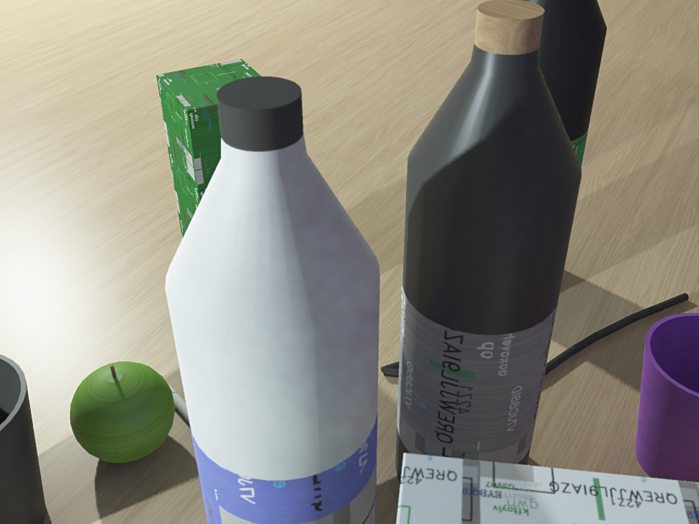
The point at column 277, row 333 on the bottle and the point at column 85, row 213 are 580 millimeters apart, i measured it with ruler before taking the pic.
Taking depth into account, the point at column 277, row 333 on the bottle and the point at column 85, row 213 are 580 millimeters apart.
